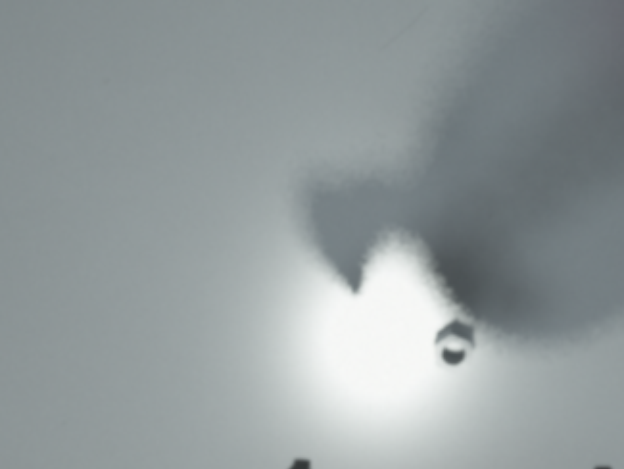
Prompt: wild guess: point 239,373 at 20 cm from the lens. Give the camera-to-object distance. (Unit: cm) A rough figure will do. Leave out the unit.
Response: 22

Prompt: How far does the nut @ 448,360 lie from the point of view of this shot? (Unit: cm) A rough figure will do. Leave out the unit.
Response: 19

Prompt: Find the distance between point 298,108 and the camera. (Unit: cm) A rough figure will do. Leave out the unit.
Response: 19

